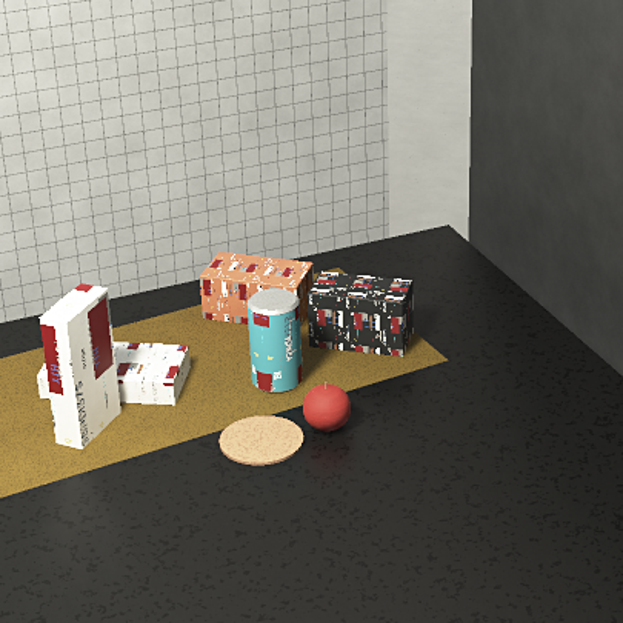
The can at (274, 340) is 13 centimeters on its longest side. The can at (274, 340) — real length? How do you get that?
True size ≈ 13.0 cm (given)
No estimate is needed, so the answer is 13.0 cm.
